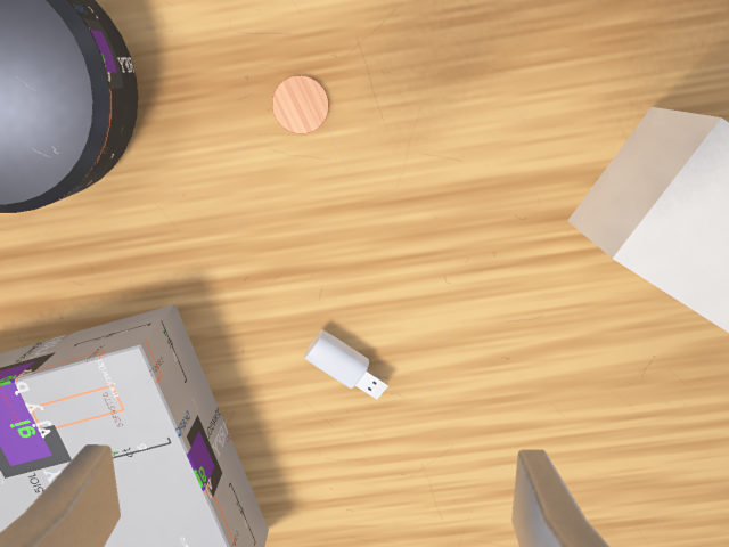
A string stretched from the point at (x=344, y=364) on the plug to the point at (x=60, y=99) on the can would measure 142 mm.
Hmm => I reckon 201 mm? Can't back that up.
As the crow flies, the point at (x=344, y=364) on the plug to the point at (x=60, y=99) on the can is 142 mm.
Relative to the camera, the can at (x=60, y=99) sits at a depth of 211 mm.
